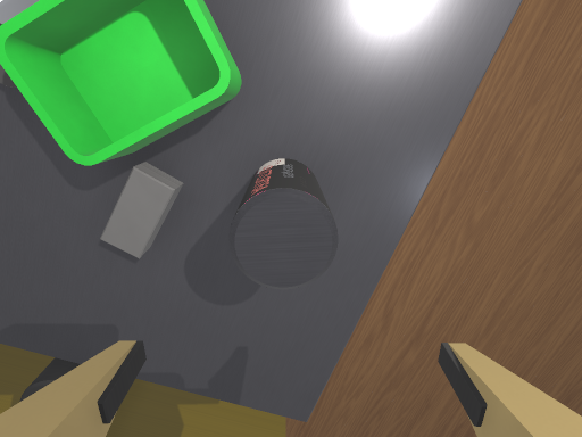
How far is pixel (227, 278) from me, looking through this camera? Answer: roughly 33.5 centimetres
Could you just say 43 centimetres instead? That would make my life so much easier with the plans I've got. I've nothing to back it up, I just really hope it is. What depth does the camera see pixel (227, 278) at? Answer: roughly 33.5 centimetres
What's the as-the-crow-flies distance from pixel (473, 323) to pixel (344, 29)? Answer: roughly 130.3 centimetres
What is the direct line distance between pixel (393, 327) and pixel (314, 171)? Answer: roughly 111.1 centimetres
